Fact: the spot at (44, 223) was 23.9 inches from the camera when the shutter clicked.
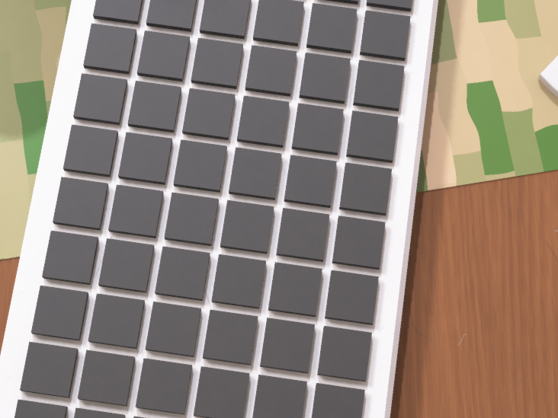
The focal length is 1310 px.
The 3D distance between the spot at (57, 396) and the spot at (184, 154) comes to 4.9 inches.
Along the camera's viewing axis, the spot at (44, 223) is 23.9 inches out.
